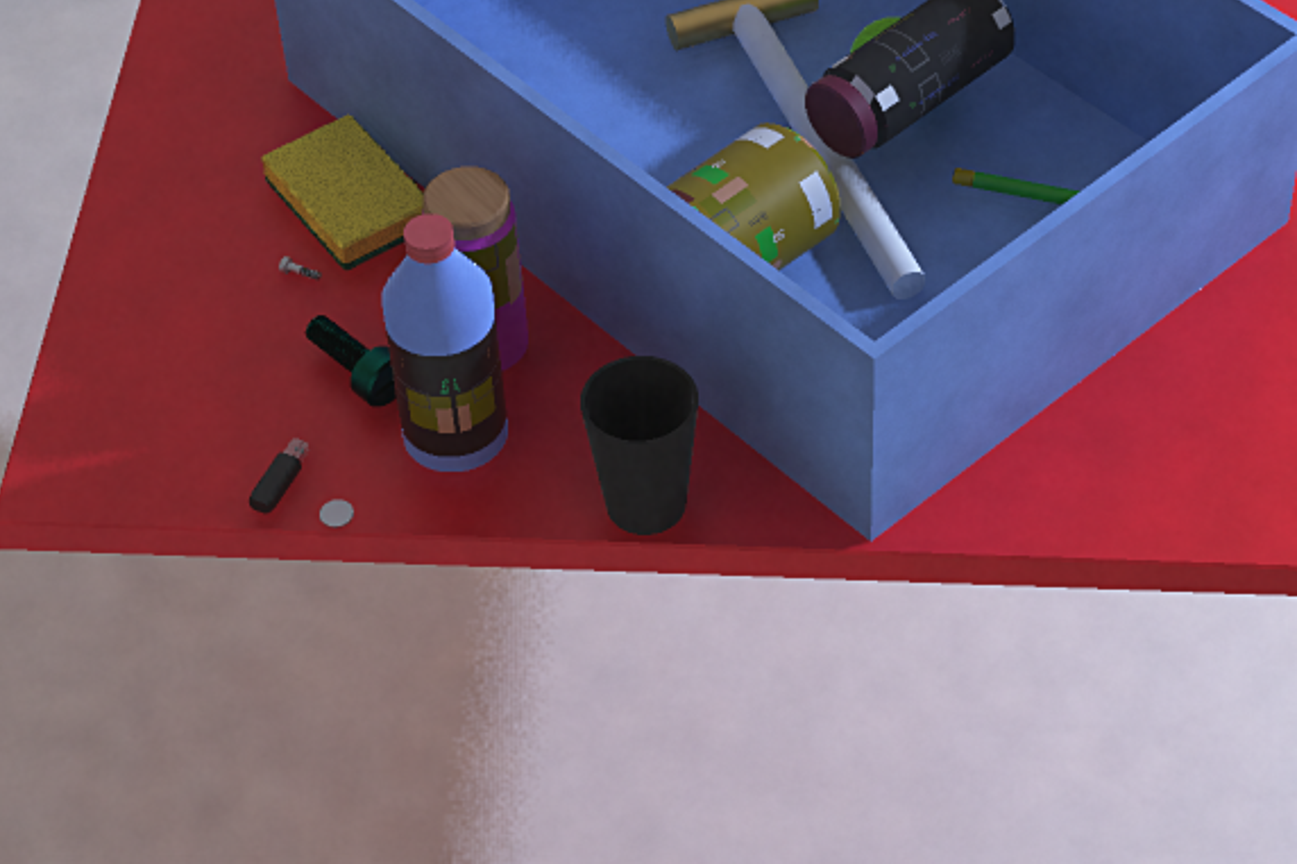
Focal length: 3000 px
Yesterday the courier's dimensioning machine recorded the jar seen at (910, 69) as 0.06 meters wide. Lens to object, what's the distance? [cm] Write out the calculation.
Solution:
Actual size ≈ 6.0 cm (as stated)
Edges: (884, 31), (936, 106)
Size in the image = √((936 - 884)² + (106 - 31)²) = 91 px
Depth = focal length · actual size / size in the image = 3000 · 6.0 / 91 = 197.8 cm
